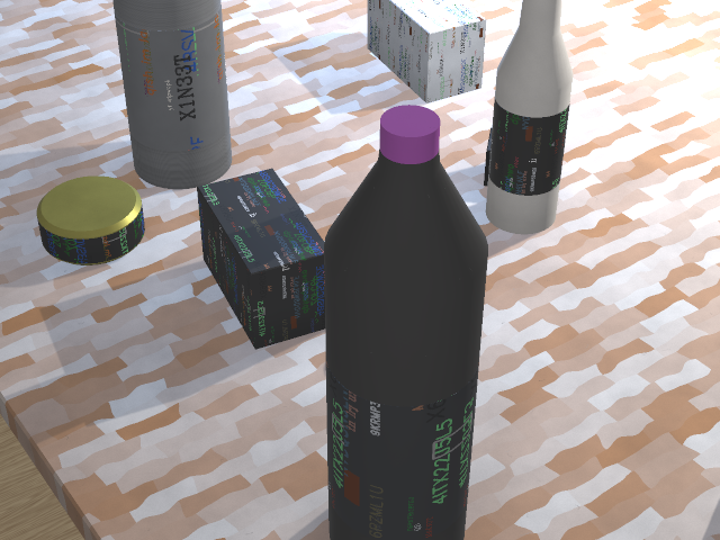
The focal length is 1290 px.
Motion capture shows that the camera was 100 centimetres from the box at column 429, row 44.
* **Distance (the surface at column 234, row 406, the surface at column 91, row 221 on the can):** 18 centimetres
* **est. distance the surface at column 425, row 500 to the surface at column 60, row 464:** 23 centimetres
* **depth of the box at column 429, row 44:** 100 centimetres
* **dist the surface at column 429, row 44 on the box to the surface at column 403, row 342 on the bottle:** 48 centimetres
